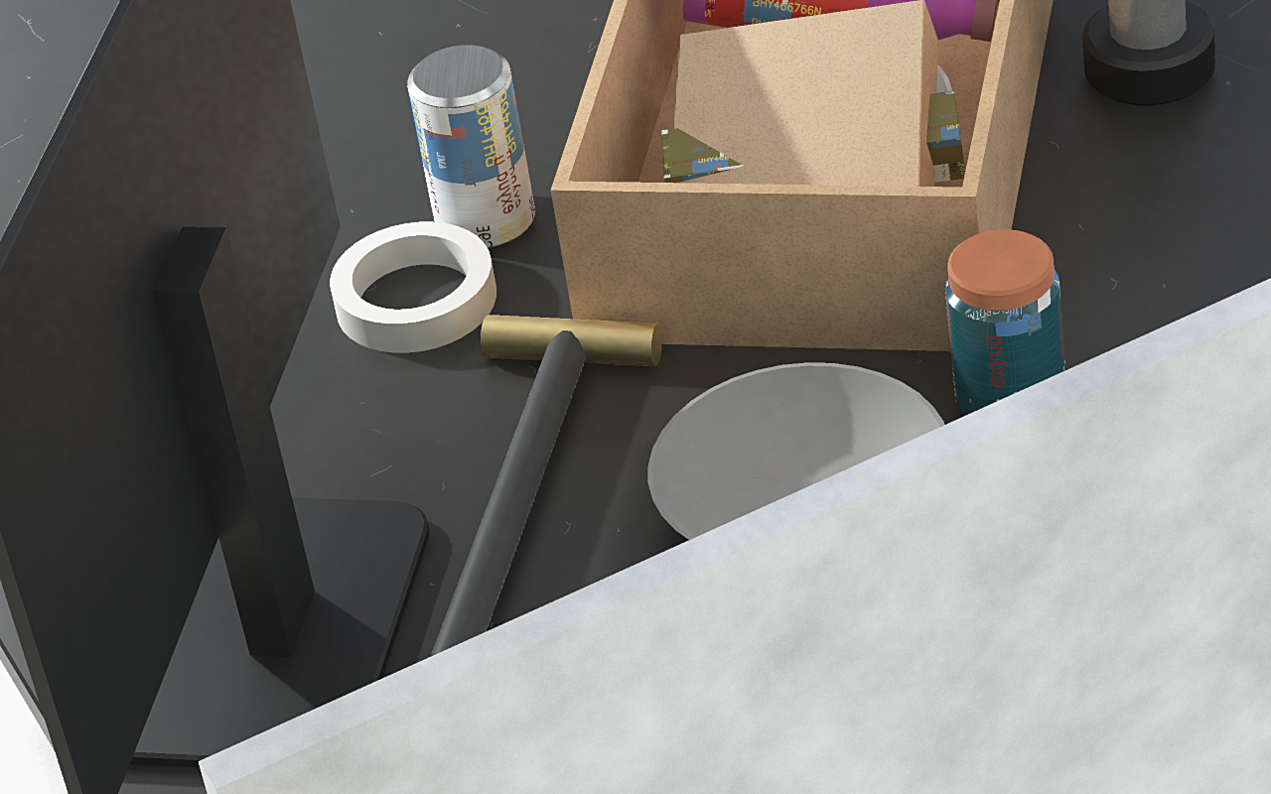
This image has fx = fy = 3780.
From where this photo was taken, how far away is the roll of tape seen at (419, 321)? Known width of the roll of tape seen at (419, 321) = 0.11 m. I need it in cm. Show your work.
True size: about 11.0 cm (as stated)
Edge pixels: (335, 304), (493, 269)
Size in pixels = sqrt((493 - 335)^2 + (304 - 269)^2) = 162 px
Depth = focal length * true size / size in pixels = 3780 * 11.0 / 162 = 256.7 cm
